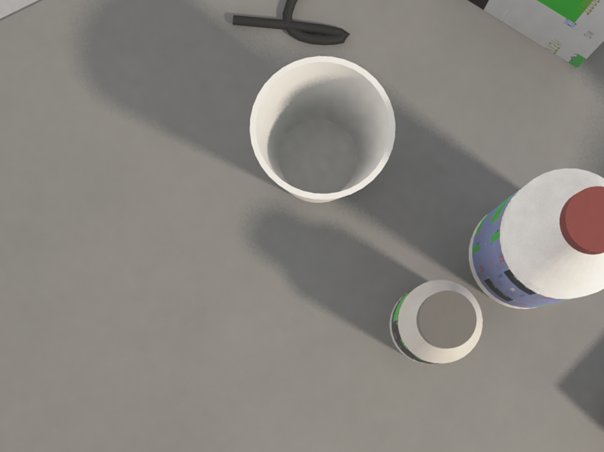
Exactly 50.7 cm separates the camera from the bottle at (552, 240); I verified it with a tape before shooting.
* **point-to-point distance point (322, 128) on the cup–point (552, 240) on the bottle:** 17.2 cm
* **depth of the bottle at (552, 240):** 50.7 cm
